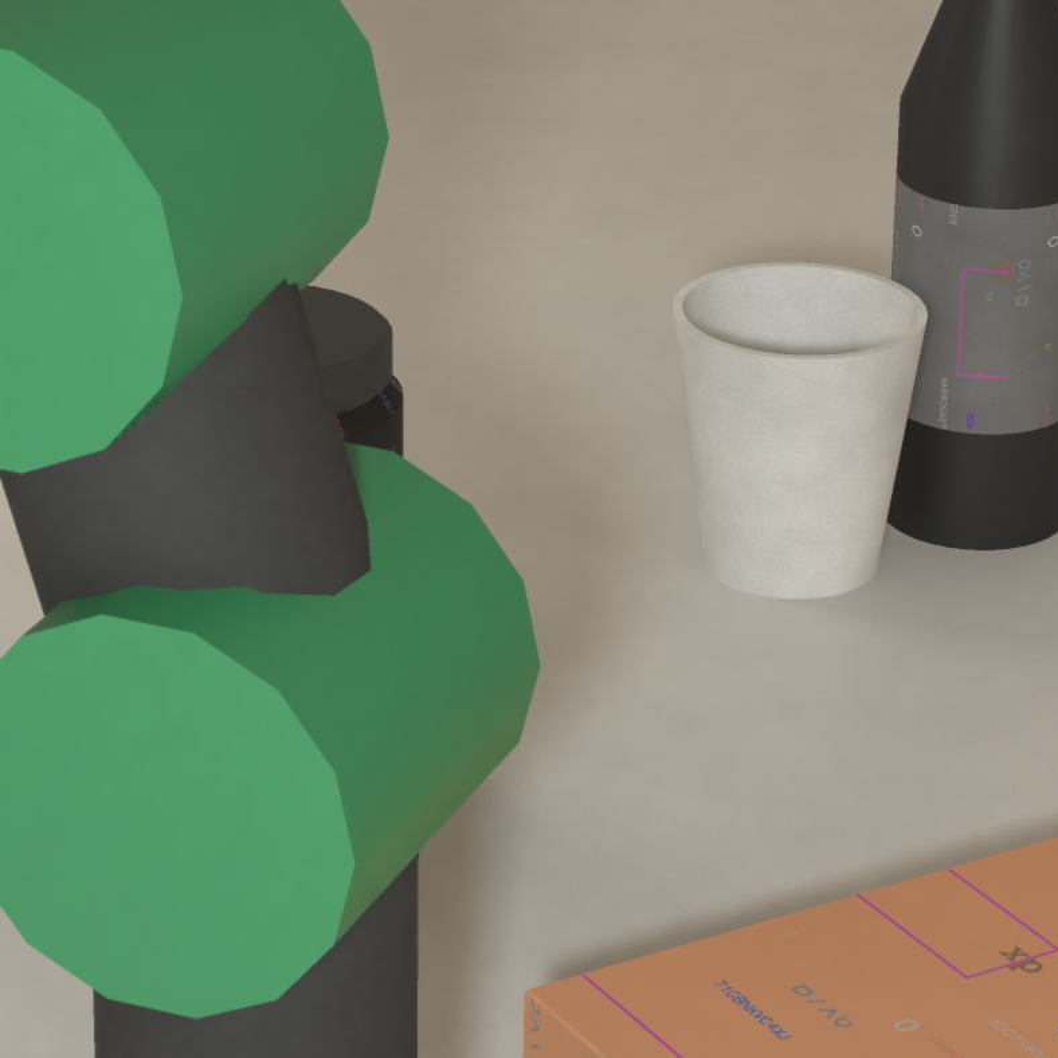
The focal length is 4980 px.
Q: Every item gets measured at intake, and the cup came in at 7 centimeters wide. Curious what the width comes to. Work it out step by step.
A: Physical size = 7.0 cm (your figure)
No estimate is needed, so the answer is 7.0 cm.
